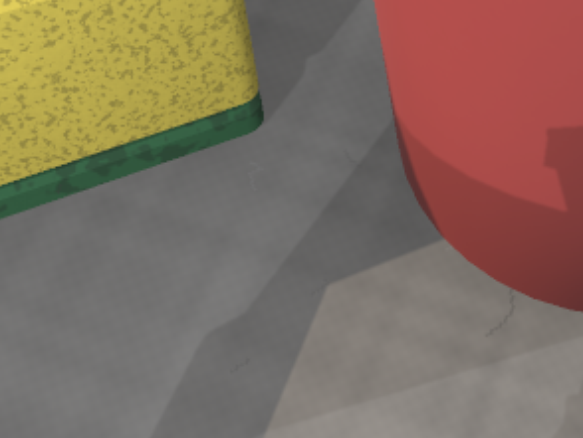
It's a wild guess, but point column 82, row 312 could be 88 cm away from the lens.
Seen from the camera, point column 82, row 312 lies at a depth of 12.1 cm.
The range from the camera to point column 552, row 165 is 8.4 cm.
